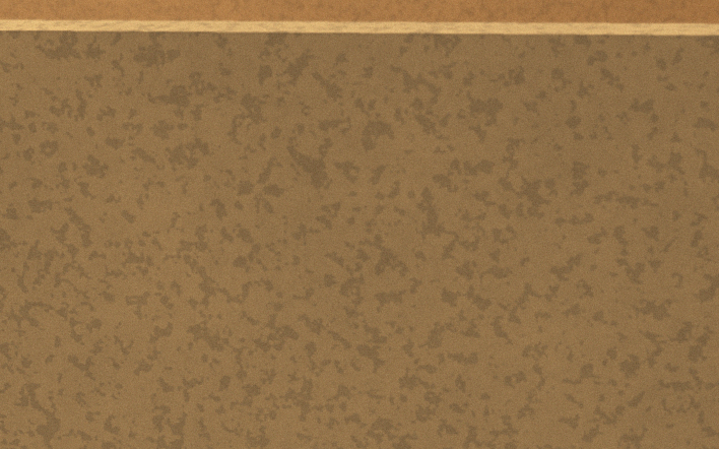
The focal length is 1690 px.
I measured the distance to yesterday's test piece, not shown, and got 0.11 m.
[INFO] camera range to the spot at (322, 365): 0.183 m.
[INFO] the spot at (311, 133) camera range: 0.176 m.
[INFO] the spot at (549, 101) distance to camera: 0.169 m.
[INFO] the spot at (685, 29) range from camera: 0.167 m.
